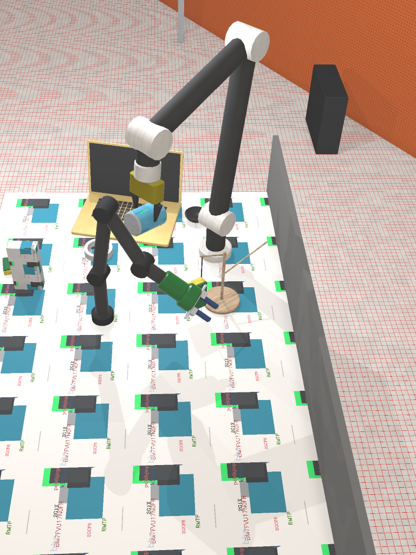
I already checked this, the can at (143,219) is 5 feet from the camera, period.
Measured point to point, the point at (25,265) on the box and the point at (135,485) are 2 feet apart.
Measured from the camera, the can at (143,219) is 5 feet away.
